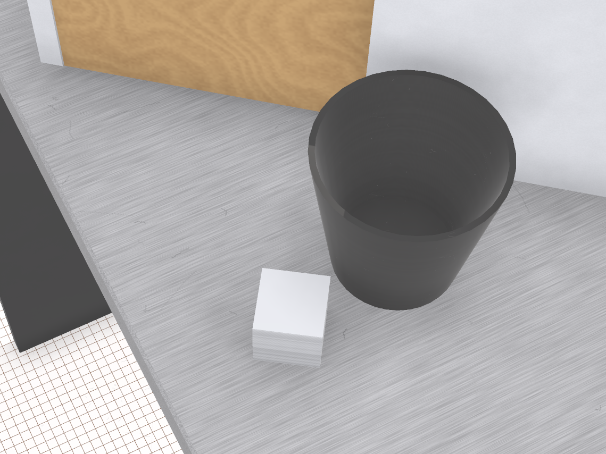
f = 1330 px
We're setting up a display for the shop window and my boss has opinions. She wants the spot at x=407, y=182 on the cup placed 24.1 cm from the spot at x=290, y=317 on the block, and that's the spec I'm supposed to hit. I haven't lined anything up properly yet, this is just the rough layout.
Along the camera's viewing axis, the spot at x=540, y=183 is 68.2 cm out.
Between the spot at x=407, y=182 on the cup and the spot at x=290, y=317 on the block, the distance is 10.3 cm.
